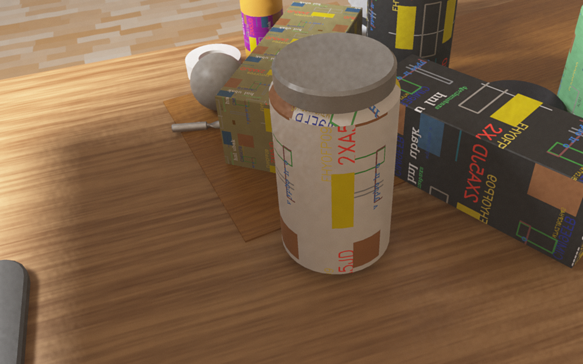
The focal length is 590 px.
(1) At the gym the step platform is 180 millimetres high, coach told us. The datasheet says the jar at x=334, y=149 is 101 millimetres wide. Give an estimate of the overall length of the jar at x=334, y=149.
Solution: Approximately 215 millimetres
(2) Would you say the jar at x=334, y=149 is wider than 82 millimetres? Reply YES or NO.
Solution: YES
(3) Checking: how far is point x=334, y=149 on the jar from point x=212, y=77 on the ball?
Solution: Approximately 323 millimetres
